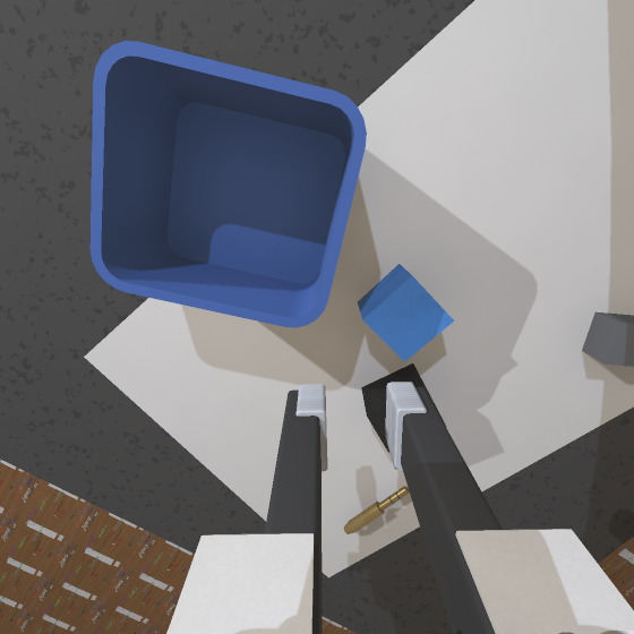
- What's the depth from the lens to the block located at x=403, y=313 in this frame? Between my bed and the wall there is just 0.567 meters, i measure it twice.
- 0.217 meters
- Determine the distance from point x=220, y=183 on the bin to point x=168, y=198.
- 0.035 meters
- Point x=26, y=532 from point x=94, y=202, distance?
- 1.63 meters
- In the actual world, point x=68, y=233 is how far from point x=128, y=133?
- 0.114 meters
